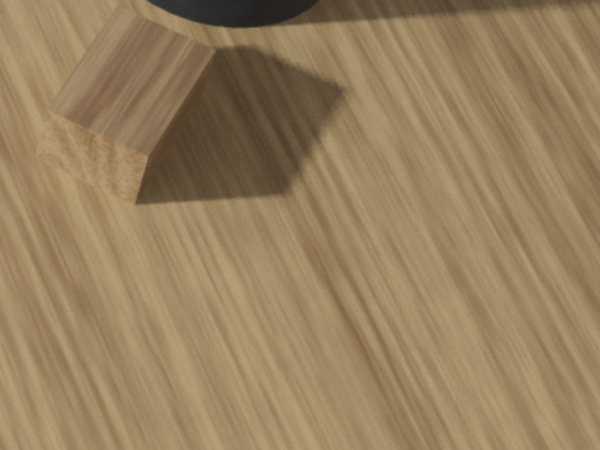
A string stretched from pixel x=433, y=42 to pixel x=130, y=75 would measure 8.8 cm.
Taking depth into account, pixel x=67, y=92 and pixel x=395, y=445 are 10.7 cm apart.
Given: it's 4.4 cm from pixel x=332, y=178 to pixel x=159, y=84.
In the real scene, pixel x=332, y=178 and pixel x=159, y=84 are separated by 4.4 cm, point to point.
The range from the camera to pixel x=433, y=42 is 65.7 cm.
